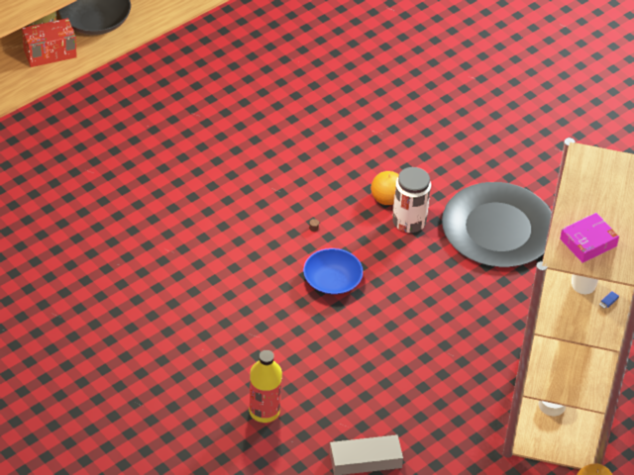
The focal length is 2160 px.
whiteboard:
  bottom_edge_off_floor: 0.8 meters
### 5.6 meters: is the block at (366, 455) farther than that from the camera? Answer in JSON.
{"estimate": false}

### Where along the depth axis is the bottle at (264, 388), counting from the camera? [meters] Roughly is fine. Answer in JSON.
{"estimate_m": 4.4}

